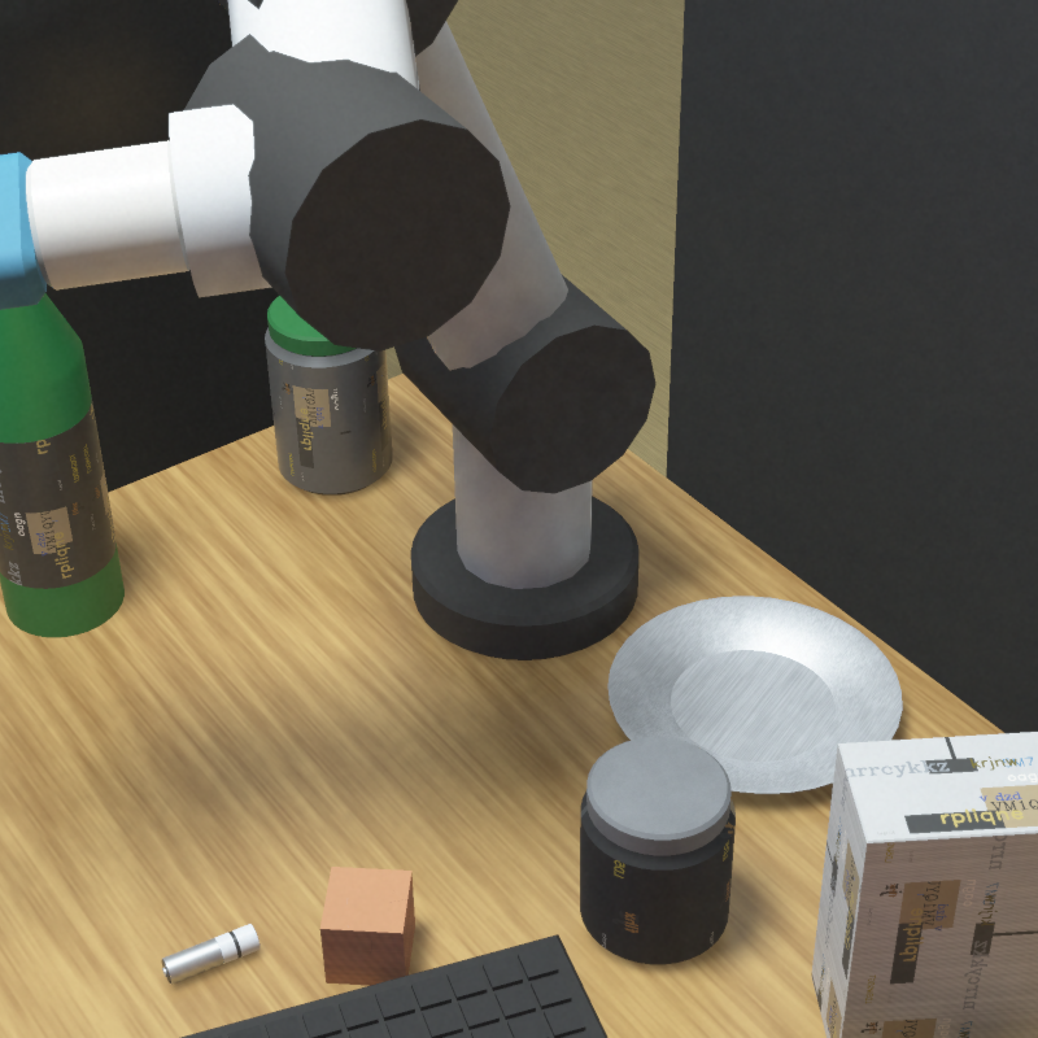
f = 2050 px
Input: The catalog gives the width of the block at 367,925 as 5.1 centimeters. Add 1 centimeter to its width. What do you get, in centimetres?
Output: 6.1 centimeters
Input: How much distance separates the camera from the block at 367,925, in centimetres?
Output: 111.6 centimeters
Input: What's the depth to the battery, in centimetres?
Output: 114.7 centimeters
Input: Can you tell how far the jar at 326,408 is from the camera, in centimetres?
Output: 144.6 centimeters
